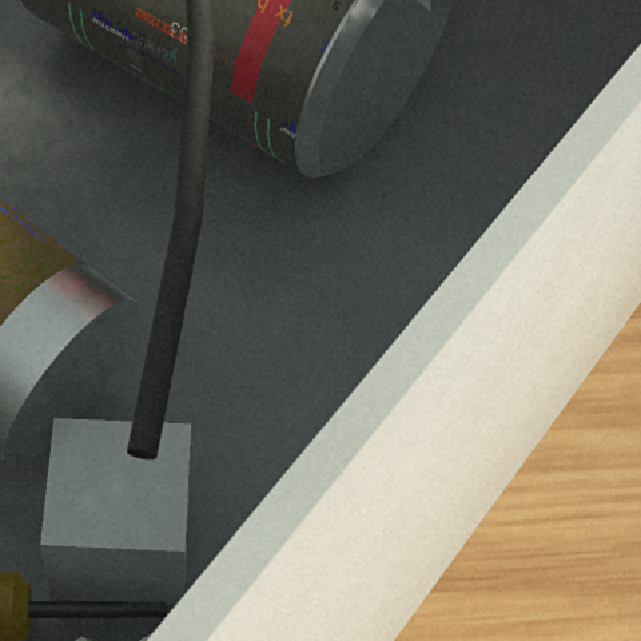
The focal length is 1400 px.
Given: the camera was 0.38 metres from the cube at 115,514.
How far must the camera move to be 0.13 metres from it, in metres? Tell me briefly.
That would be 0.25 metres.
